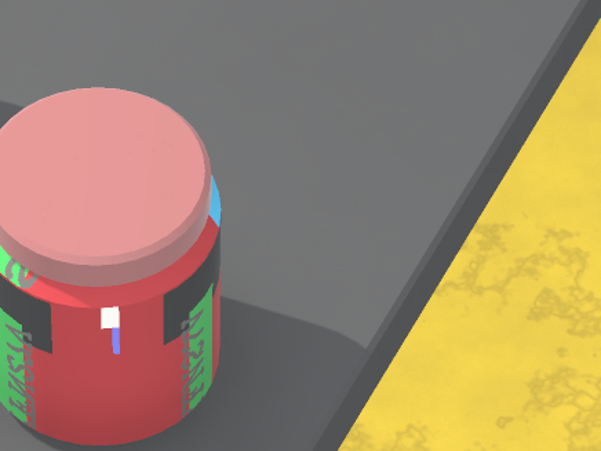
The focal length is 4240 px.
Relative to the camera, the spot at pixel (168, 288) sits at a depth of 135 centimetres.
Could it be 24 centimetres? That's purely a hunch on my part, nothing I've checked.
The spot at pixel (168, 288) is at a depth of 135 centimetres.
